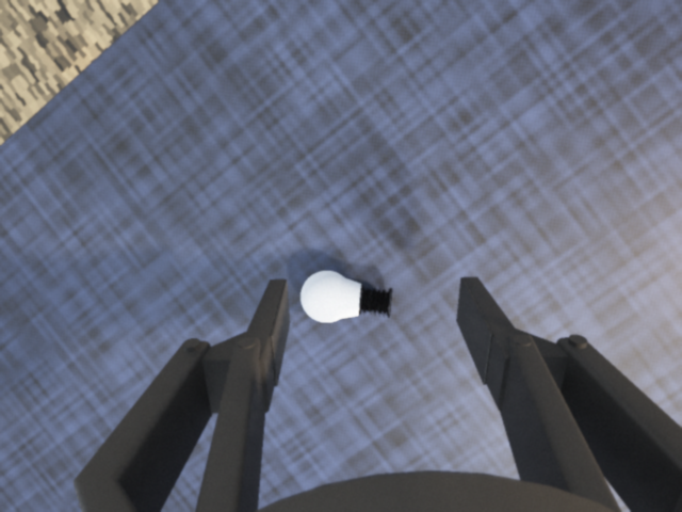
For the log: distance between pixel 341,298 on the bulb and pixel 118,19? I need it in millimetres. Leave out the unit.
1129
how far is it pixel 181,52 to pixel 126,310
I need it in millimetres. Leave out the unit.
126
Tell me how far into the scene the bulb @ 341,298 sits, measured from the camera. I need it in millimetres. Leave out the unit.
191
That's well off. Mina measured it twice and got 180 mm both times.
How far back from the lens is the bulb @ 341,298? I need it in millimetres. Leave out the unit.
180
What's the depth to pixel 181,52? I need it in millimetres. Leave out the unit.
195
